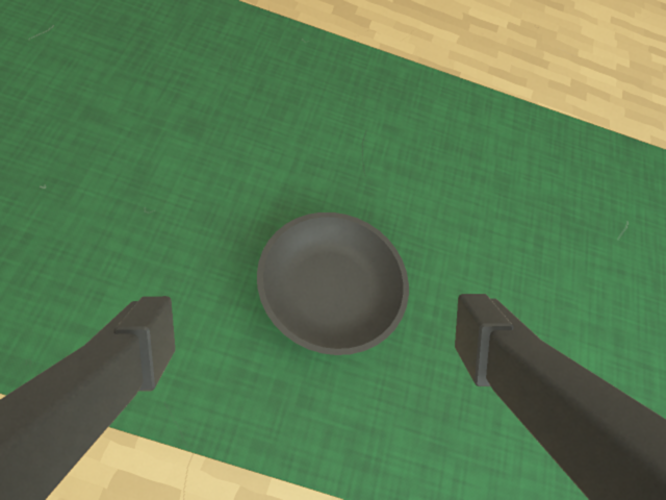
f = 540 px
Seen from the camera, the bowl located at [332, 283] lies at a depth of 282 millimetres.
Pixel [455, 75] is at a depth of 376 millimetres.
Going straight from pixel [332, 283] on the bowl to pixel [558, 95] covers 230 millimetres.
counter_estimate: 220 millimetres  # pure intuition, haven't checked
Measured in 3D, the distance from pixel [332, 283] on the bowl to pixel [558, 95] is 230 millimetres.
